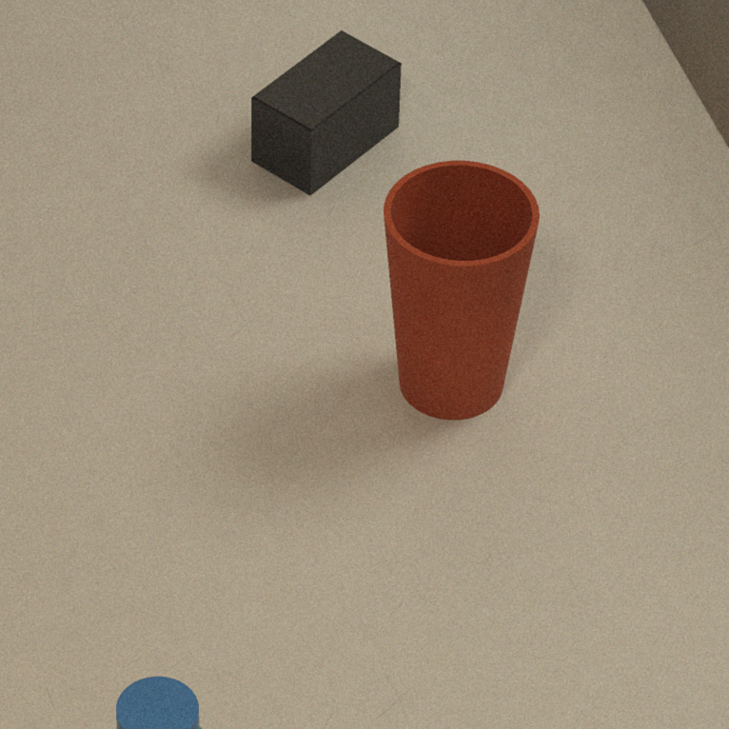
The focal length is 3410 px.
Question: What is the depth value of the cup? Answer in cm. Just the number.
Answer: 142

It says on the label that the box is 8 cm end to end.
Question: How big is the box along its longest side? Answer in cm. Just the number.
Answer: 8

